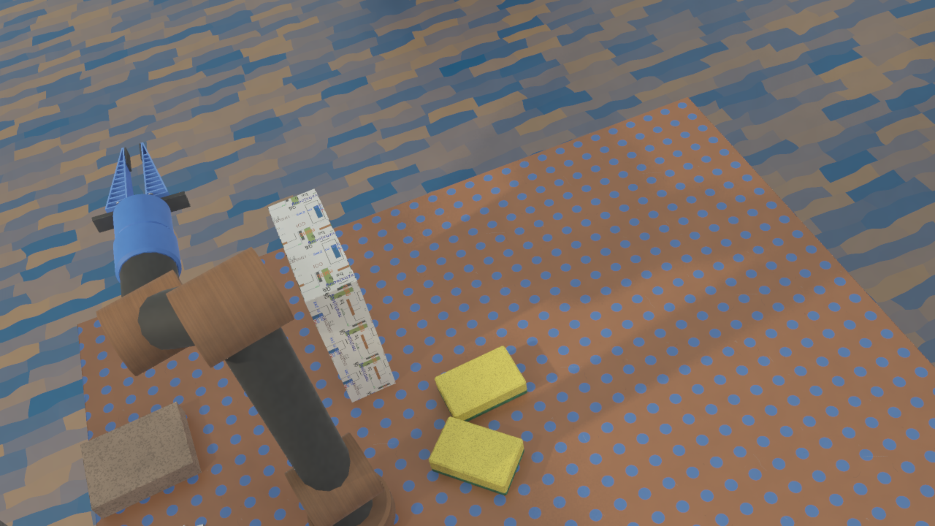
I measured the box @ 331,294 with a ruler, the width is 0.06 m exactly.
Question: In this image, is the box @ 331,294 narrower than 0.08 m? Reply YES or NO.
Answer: YES

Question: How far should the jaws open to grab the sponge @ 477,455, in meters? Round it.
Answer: 0.07 m

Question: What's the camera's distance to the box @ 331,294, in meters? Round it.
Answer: 0.94 m

